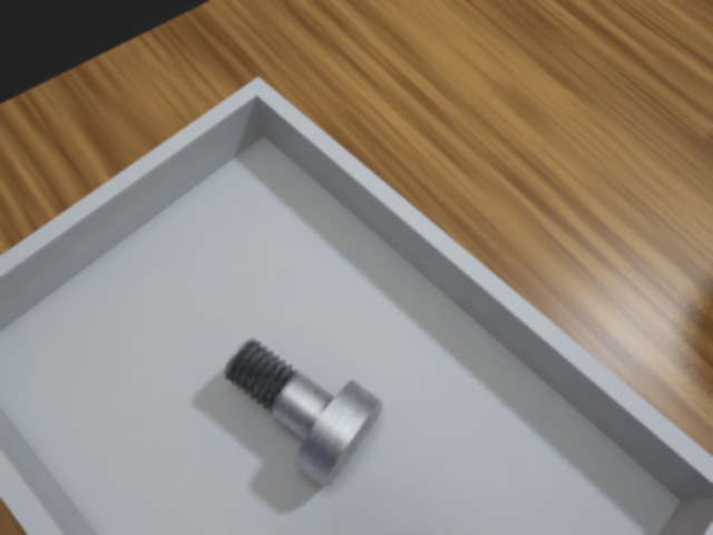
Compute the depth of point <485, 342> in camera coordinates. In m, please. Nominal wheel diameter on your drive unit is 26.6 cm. approx. 0.203m
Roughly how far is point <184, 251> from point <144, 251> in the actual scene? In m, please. approx. 0.015m
